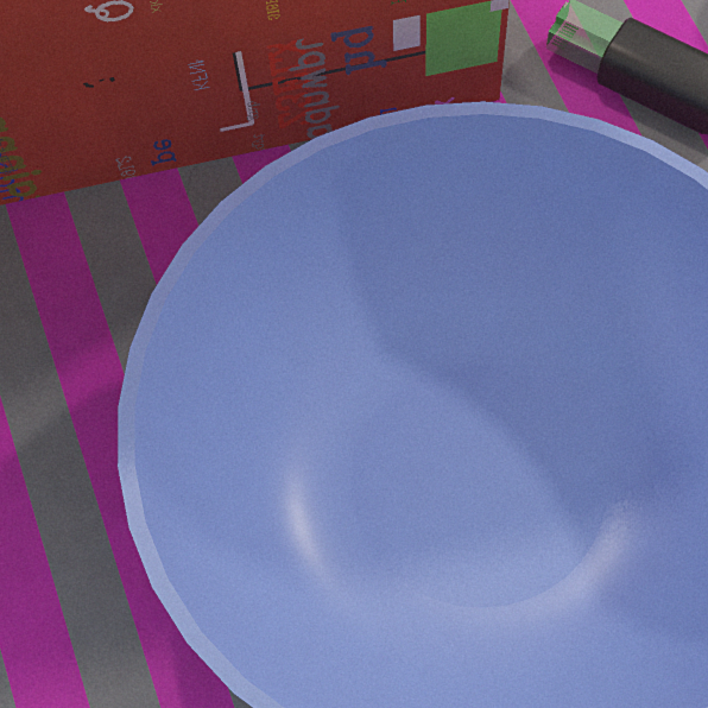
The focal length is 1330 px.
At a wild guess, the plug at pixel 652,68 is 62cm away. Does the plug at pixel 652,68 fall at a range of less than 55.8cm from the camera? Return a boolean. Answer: True
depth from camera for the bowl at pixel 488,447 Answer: About 28.1cm from the camera.
